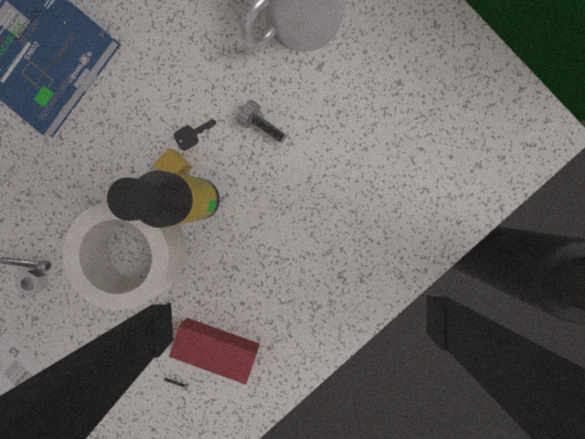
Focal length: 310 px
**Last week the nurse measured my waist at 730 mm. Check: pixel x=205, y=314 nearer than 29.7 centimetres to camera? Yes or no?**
No.

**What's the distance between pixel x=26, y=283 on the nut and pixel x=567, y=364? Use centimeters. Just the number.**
47.9

